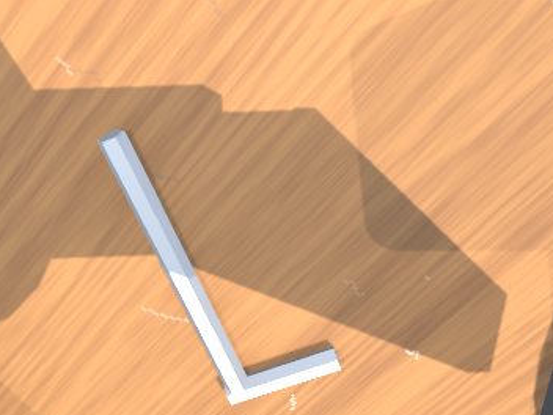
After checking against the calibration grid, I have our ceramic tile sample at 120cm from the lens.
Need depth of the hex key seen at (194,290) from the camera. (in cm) 11cm
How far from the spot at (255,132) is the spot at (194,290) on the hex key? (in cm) 2.7cm
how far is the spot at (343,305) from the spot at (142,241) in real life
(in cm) 3.5cm
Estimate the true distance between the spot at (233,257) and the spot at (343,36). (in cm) 3.8cm
